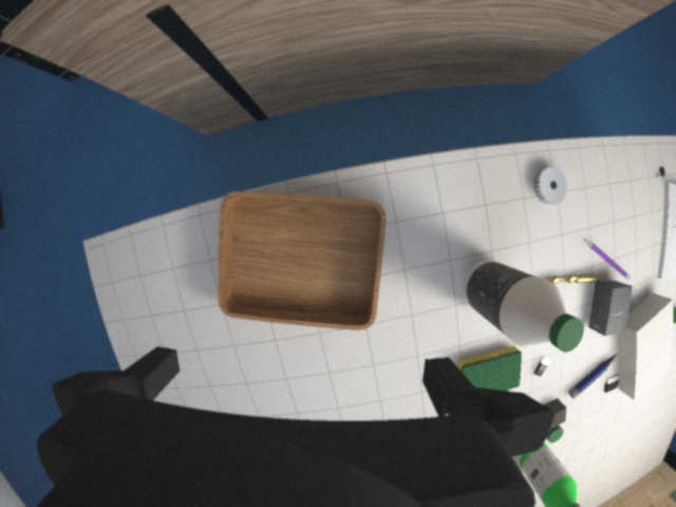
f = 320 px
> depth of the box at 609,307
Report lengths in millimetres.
about 340 mm
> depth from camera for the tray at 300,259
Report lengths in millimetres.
about 379 mm
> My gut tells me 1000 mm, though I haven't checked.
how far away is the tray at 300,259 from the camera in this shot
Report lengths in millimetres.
about 379 mm
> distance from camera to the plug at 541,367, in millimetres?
about 389 mm
